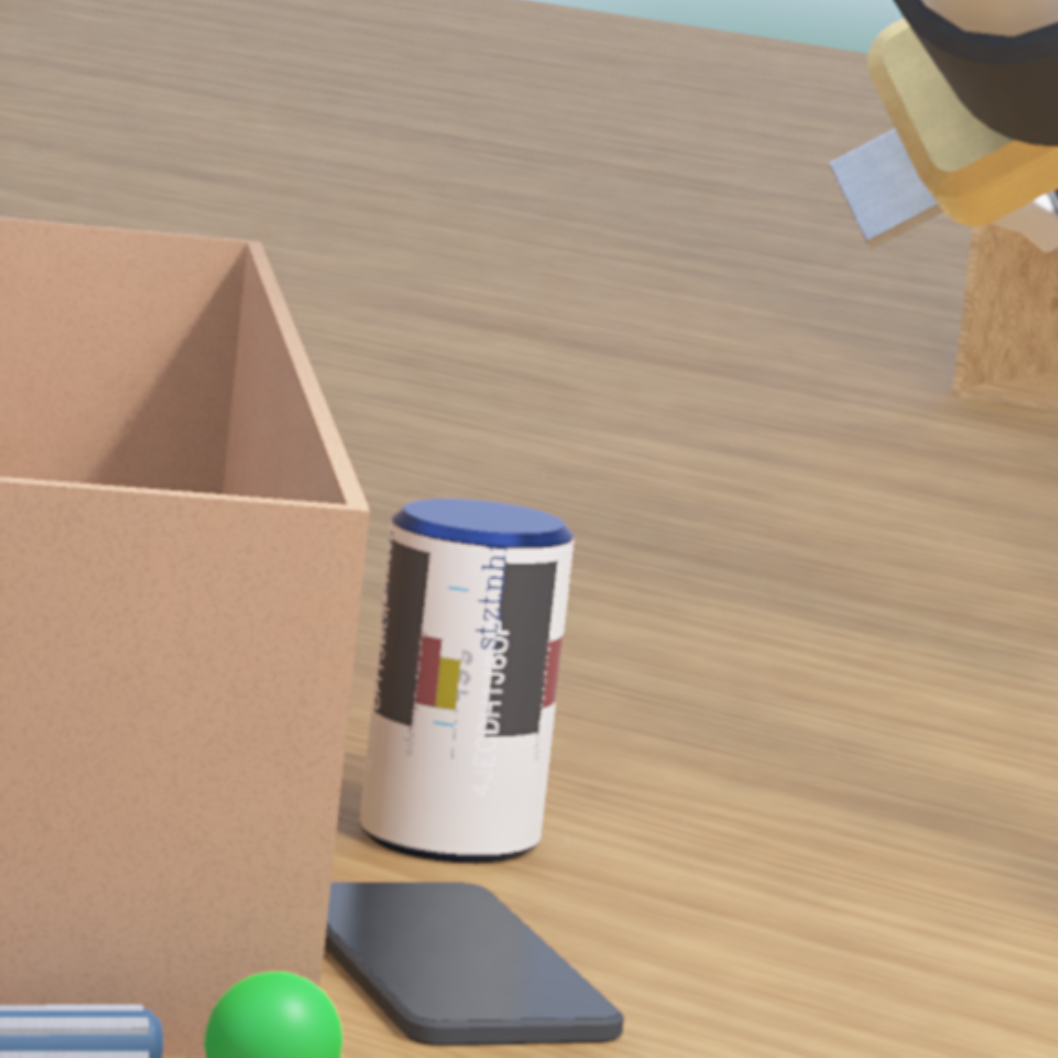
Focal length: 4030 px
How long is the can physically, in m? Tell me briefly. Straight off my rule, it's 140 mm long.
0.14 m end to end.
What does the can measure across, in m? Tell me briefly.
0.07 m wide.
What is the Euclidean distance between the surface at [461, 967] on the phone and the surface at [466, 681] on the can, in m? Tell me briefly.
0.17 m
